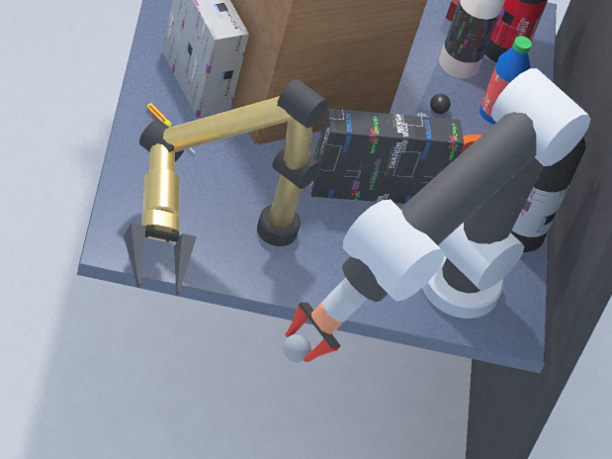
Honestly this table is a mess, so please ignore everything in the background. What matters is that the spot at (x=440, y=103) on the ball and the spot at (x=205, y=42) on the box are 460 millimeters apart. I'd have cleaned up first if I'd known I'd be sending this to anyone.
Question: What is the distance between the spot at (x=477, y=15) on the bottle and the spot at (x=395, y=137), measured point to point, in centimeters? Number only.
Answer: 37

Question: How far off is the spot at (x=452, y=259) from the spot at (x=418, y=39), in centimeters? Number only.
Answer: 62

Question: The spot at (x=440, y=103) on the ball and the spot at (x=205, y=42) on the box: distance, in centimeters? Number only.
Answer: 46

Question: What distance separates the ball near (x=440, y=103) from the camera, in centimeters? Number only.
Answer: 347

